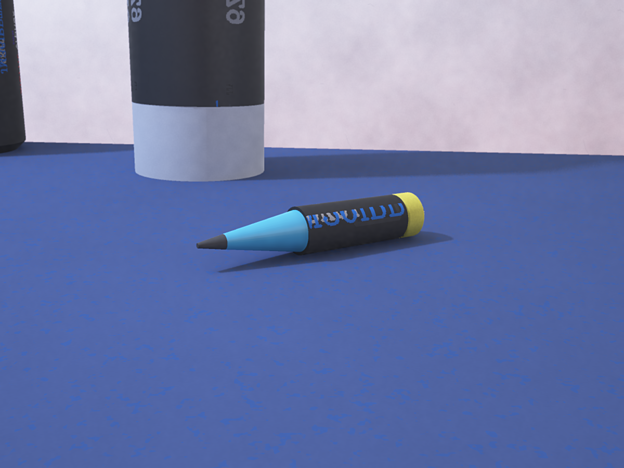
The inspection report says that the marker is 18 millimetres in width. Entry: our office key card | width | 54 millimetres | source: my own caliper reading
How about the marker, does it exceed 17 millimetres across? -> yes
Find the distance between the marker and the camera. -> approximately 243 millimetres
